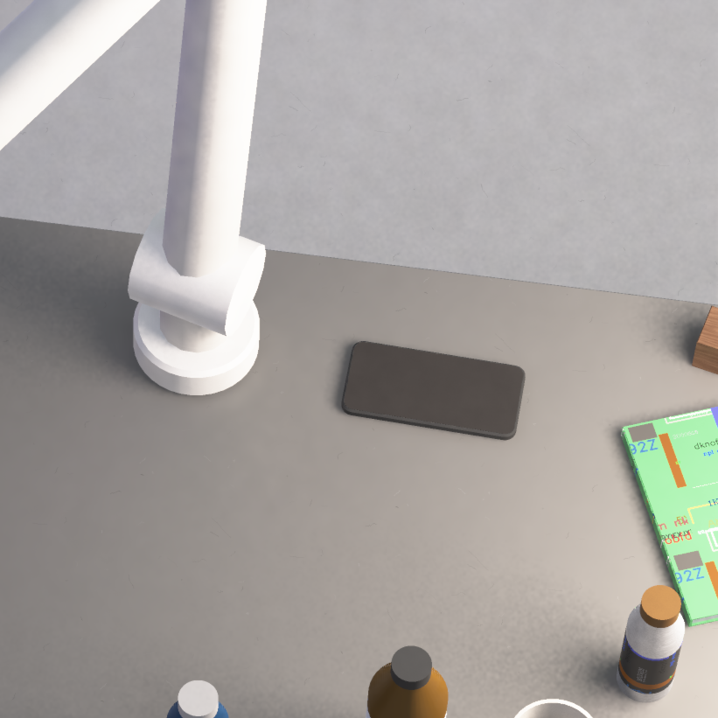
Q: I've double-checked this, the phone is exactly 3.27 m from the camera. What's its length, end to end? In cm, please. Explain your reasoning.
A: Distance from the camera = 327.0 cm (from the question)
Opposite edges: (346, 376), (521, 404)
Span in pixels = √((521 − 346)² + (404 − 376)²) = 177 px
Focal length ≈ 4030 px
Actual span = distance from the camera × span in pixels / focal length = 327.0 × 177 / 4030 = 14.4 cm
